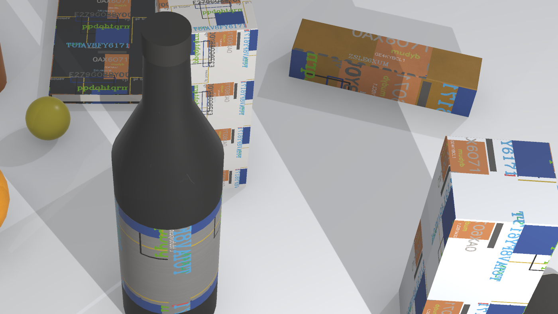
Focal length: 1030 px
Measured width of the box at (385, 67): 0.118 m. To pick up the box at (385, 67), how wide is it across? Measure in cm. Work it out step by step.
Real span ≈ 11.8 cm (your figure)
No estimate is needed, so the answer is 11.8 cm.
